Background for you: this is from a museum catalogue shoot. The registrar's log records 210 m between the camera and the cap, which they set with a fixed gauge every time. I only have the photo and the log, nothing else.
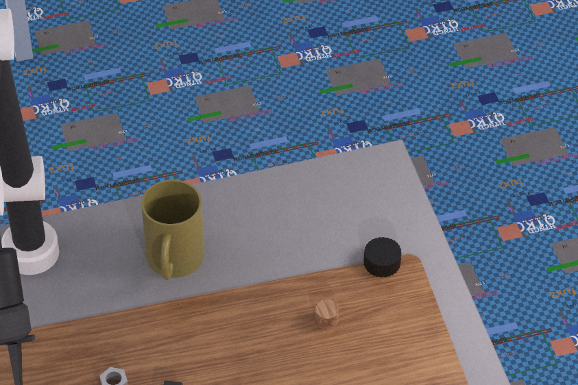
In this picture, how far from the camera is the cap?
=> 210 m can't be right. It looks like about 2.43 m.
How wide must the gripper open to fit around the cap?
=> 0.05 m
